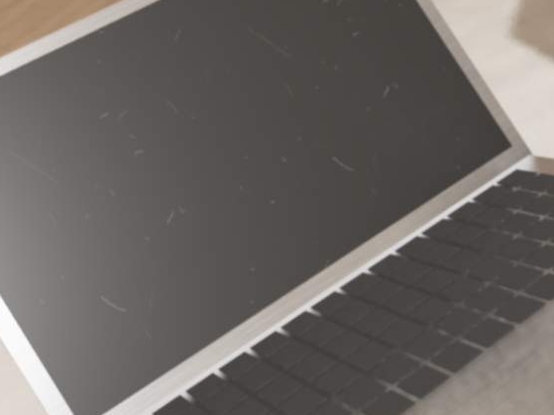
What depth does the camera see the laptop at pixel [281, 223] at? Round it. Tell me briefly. About 51 cm.
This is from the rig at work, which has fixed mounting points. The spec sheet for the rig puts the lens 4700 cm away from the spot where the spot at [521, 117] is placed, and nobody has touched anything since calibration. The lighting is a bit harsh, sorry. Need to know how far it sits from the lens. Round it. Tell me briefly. 4700 cm can't be right. It looks like about 65 cm.
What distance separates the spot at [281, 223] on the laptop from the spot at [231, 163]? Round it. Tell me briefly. ~4 cm
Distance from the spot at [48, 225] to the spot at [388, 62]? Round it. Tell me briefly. Estimated: 21 cm.
